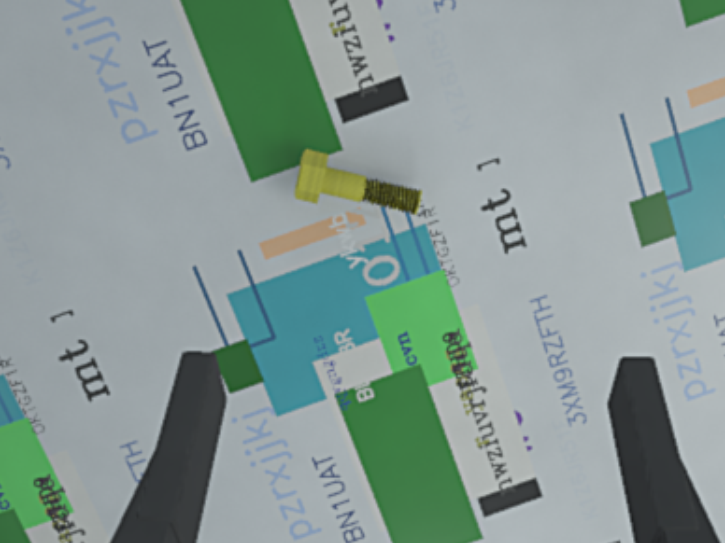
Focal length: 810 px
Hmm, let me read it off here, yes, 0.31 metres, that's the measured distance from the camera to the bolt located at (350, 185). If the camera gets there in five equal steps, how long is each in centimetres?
6.2 centimetres
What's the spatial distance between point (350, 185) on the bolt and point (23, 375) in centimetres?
Approximately 15.6 centimetres
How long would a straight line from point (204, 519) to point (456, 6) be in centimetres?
Approximately 23.8 centimetres
